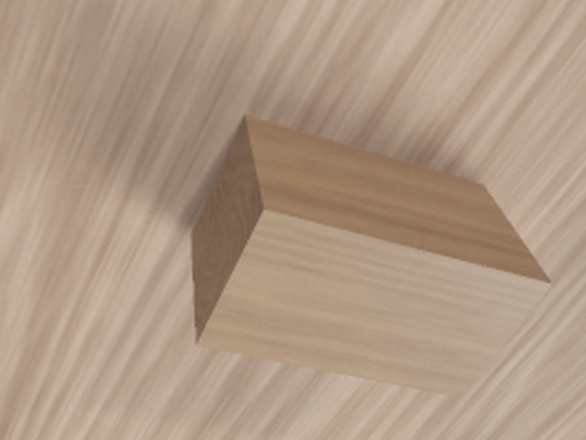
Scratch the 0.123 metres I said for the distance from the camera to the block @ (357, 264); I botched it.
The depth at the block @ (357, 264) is 0.145 metres.
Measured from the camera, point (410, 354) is 0.166 metres away.
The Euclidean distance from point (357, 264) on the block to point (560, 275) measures 0.097 metres.
